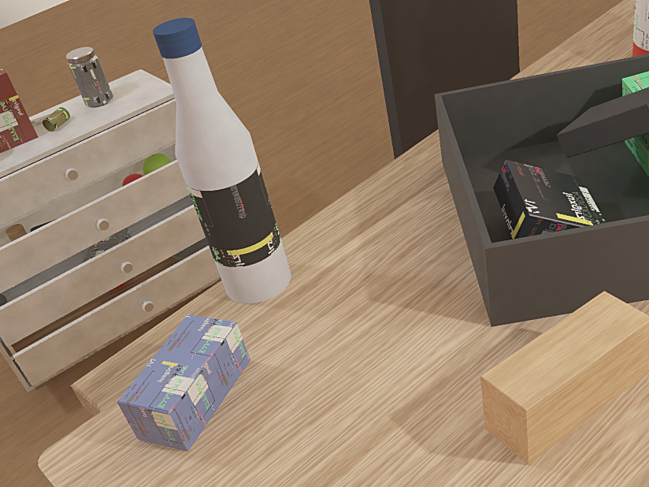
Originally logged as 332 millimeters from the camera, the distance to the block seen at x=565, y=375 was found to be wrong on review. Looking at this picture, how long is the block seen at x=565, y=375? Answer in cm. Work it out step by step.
Depth ≈ 49.8 cm
Opposite edges: (489, 432), (644, 313)
Apparent size = √((644 - 489)² + (432 - 313)²) = 195 px
Focal length ≈ 760 px
True size = depth · apparent size / focal length = 49.8 · 195 / 760 = 12.8 cm
